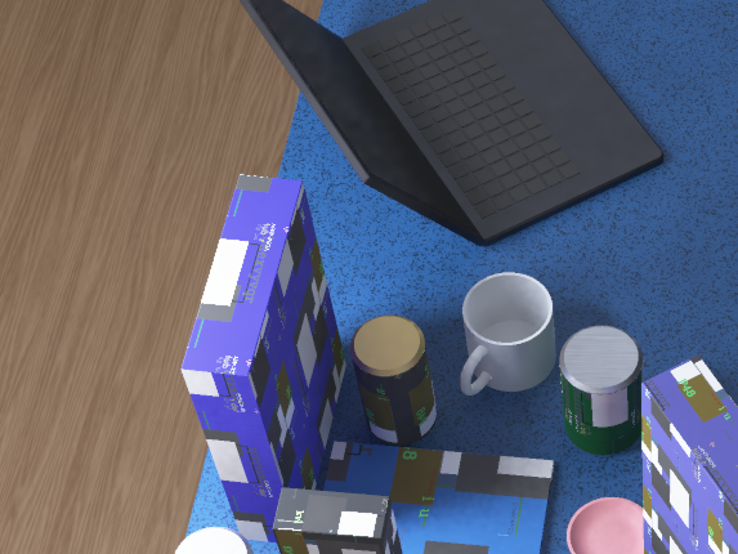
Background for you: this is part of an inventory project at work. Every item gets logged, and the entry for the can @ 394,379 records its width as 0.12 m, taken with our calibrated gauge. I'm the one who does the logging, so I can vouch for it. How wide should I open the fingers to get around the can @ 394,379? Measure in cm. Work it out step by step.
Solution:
Real span = 12.0 cm (from the question)
Answer: 12.0 cm
